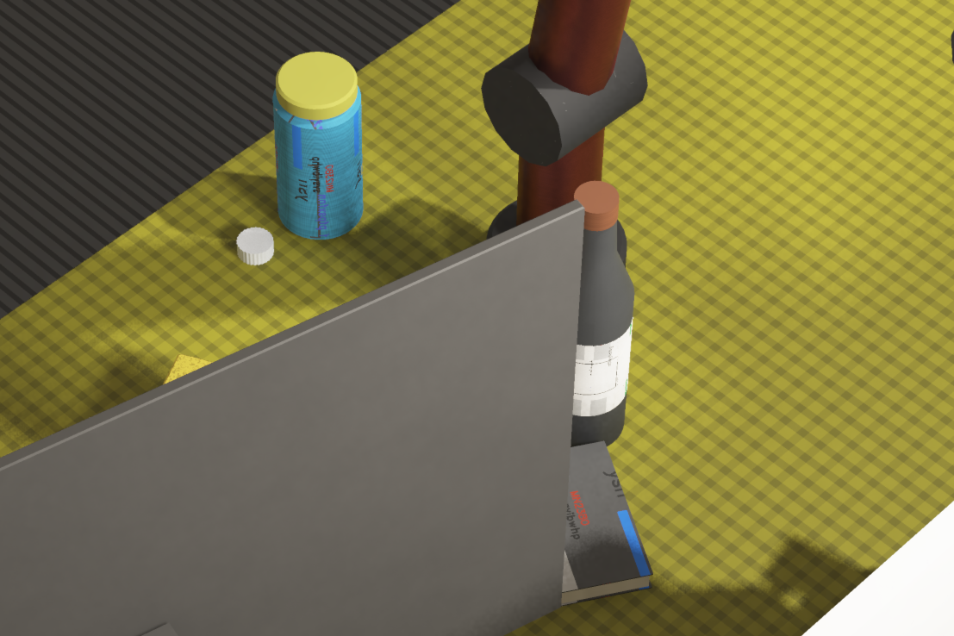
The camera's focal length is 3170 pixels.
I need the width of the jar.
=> The physical width of the jar comes out to 0.06 m.
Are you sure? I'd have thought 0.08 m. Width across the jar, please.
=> The physical width of the jar comes out to 0.06 m.
